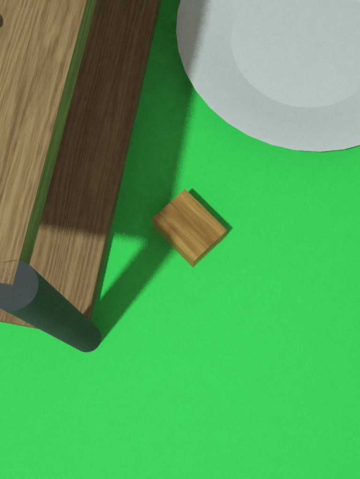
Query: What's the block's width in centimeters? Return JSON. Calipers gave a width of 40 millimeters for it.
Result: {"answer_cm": 4}
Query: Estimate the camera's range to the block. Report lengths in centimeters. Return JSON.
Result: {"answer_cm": 37.1}
